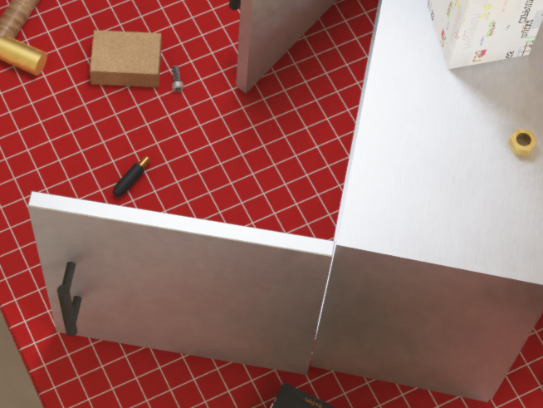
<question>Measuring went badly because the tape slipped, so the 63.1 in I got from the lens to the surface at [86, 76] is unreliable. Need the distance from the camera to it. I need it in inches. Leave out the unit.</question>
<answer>62.3</answer>
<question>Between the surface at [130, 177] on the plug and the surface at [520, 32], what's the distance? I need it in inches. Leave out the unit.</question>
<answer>18.5</answer>
